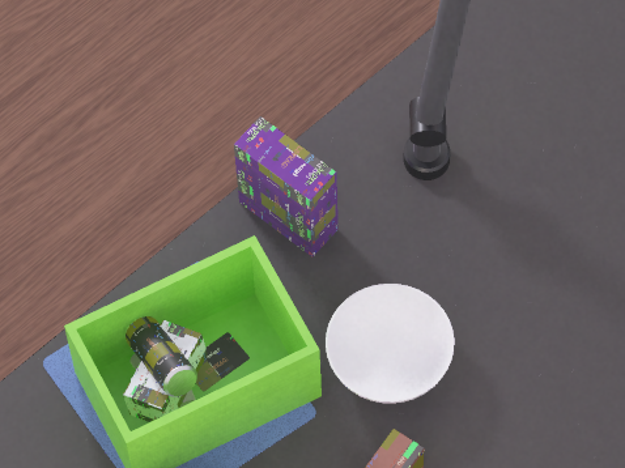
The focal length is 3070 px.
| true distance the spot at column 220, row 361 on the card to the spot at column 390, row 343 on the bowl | 25 cm |
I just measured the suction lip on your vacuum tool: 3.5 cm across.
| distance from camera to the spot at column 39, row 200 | 550 cm |
